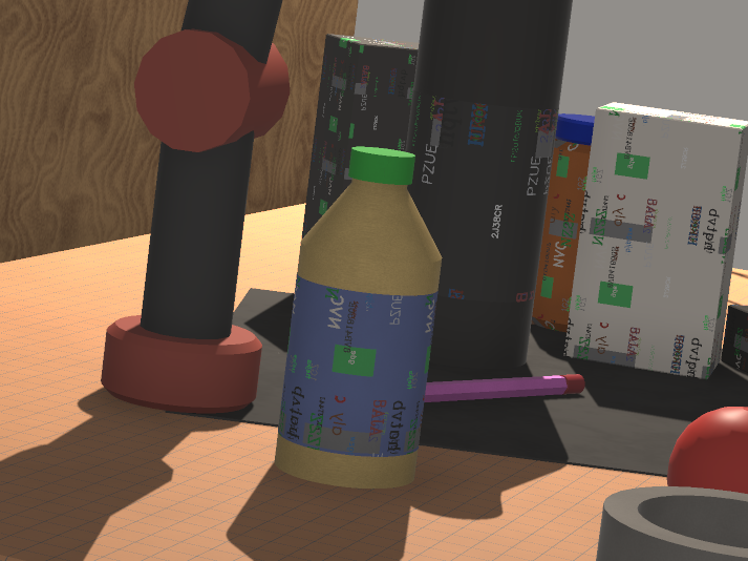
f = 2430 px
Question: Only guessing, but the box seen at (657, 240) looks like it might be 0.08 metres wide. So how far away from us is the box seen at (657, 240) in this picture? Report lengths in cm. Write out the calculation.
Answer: Actual size: about 9.4 cm
Edges: (580, 230), (733, 250)
Apparent size = sqrt((733 - 580)^2 + (250 - 230)^2) = 154 px
Distance = focal length * actual size / apparent size = 2430 * 9.4 / 154 = 148.3 cm
